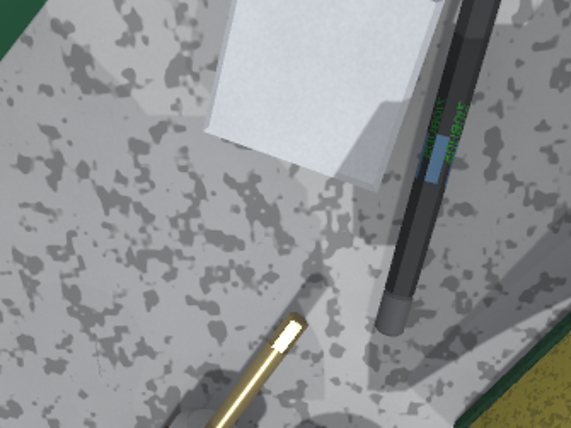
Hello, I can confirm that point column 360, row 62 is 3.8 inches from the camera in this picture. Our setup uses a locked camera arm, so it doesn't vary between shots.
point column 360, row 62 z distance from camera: 3.8 inches
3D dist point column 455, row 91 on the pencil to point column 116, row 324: 5.5 inches
